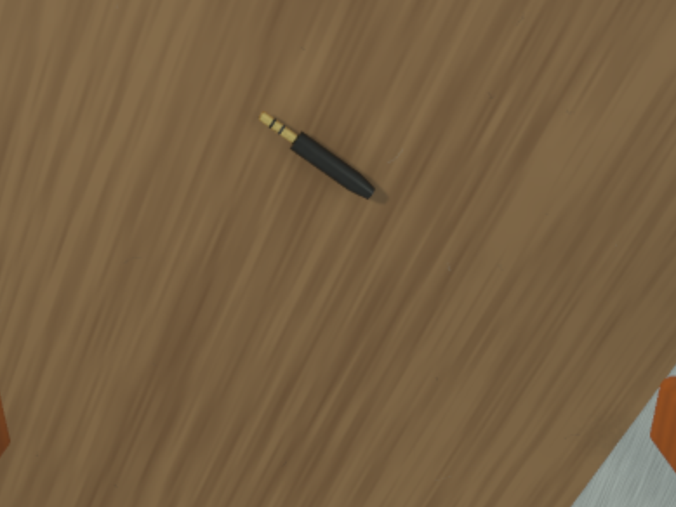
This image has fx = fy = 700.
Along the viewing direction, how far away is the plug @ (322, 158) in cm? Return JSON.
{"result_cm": 23.3}
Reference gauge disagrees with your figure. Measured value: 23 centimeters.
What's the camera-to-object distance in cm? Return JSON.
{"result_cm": 23}
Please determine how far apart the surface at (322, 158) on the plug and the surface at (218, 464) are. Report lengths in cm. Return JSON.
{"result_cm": 13.3}
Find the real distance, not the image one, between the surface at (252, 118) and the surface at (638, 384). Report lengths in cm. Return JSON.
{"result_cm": 18.1}
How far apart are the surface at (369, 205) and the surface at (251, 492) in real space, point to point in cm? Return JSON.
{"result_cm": 13.1}
